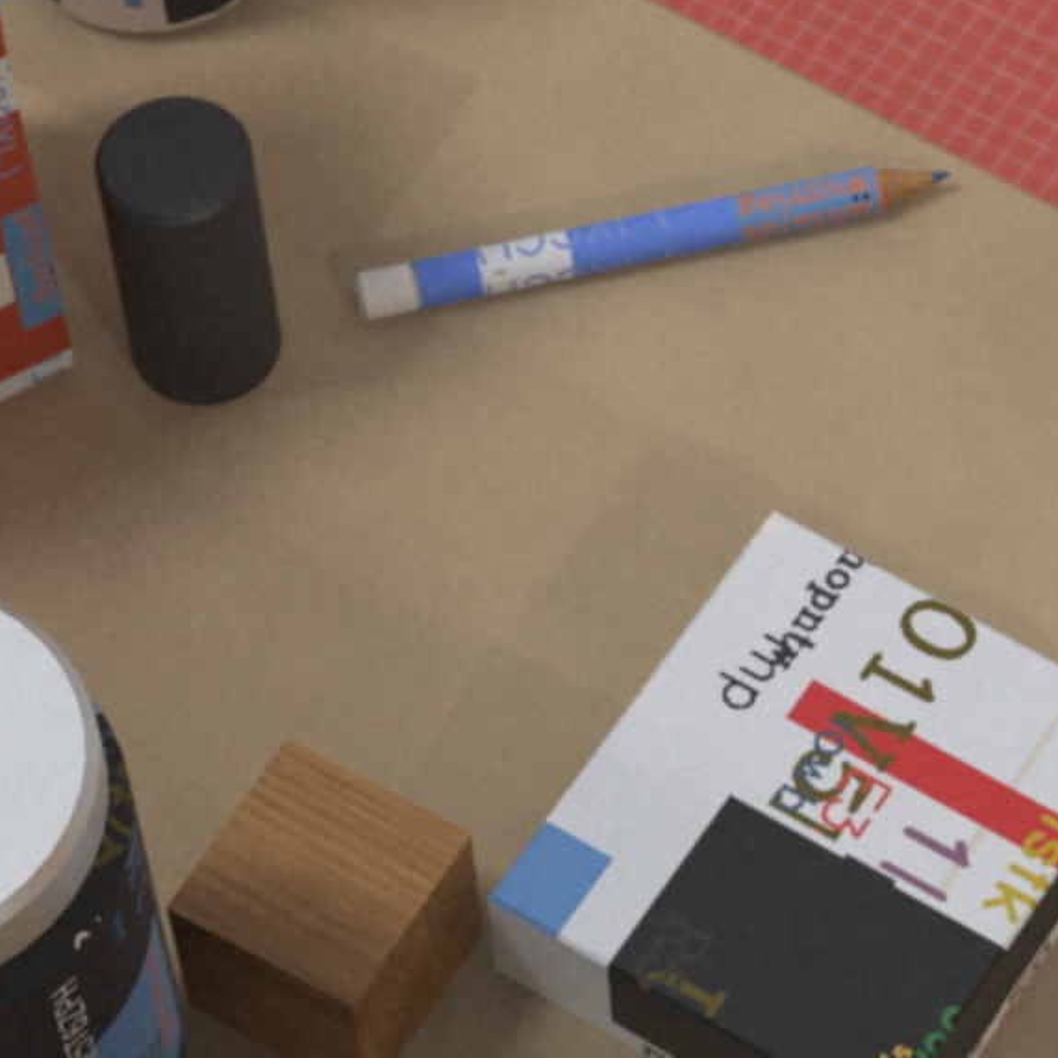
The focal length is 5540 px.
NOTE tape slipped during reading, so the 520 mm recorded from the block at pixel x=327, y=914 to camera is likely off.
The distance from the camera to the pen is 1022 mm.
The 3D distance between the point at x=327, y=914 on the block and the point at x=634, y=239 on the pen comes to 162 mm.
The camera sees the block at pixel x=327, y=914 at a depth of 915 mm.
